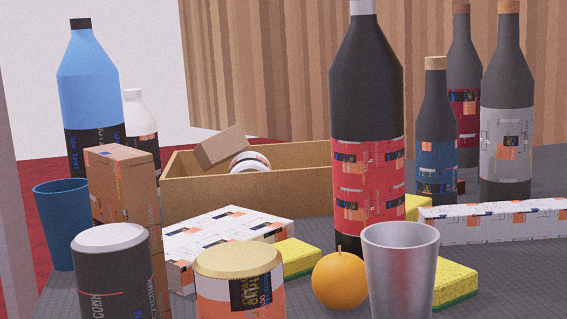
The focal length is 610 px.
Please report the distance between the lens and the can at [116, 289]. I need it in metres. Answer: 0.52
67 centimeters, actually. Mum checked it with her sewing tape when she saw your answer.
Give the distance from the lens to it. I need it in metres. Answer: 0.67
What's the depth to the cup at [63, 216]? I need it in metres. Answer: 0.978
